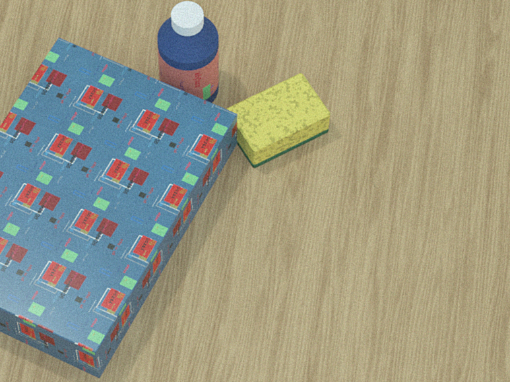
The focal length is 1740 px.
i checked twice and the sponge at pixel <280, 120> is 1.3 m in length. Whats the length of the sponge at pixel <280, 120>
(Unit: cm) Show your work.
1.3 m can't be right, so I'll go by the picture.
Depth ≈ 167.7 cm
Edges: (237, 140), (321, 99)
Apparent size = sqrt((321 - 237)^2 + (140 - 99)^2) = 93 px
True size = depth * apparent size / focal length = 167.7 * 93 / 1740 = 9.0 cm
